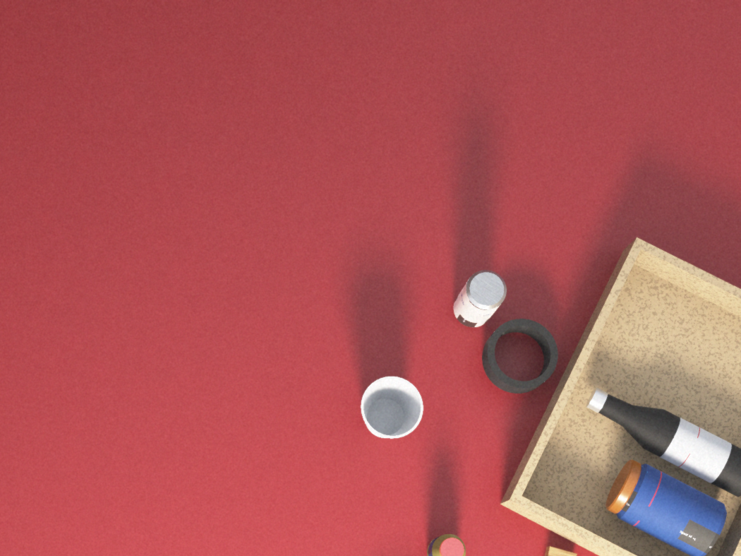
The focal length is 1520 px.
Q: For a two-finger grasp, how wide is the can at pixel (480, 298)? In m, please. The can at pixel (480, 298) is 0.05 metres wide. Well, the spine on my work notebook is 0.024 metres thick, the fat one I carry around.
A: 0.05 metres.
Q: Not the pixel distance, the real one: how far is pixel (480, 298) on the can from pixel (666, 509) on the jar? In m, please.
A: 0.36 metres.
